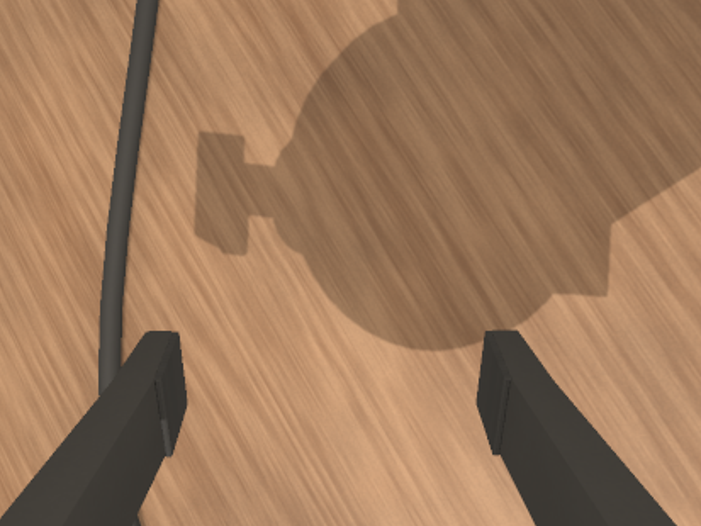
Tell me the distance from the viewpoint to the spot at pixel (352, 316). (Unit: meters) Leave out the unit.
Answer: 0.18
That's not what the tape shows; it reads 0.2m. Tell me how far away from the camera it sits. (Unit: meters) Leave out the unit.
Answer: 0.2
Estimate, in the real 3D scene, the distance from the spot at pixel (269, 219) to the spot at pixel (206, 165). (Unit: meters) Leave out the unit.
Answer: 0.03
